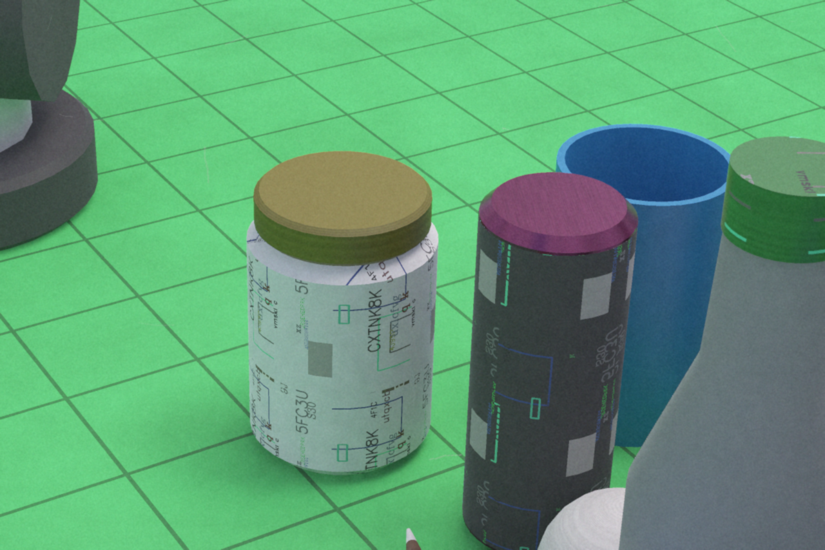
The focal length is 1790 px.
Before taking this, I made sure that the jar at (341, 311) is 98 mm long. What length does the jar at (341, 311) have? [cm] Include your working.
Physical size ≈ 9.8 cm, as given
So the length is 9.8 cm.
